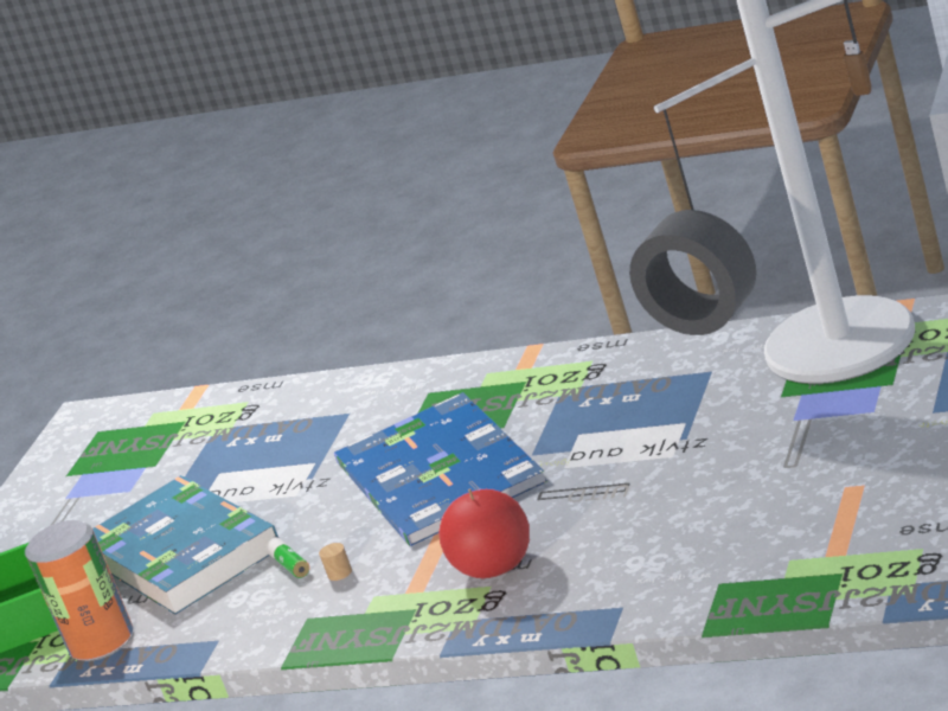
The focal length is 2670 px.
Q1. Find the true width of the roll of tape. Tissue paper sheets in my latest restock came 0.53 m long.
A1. ~0.11 m

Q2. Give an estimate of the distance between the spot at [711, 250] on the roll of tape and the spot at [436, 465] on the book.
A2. ~0.37 m

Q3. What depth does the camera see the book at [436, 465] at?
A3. ~2.64 m

